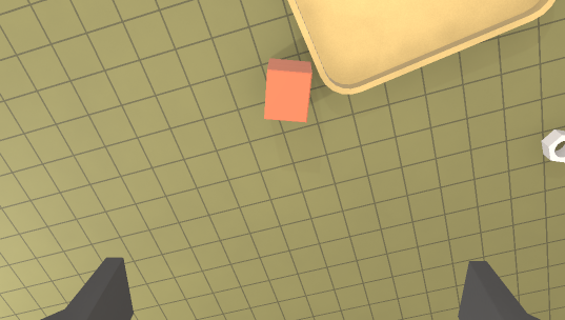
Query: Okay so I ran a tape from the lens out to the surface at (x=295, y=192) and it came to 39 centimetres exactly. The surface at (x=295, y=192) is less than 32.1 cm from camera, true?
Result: no
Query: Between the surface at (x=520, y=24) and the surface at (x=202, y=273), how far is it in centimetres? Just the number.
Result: 34.6
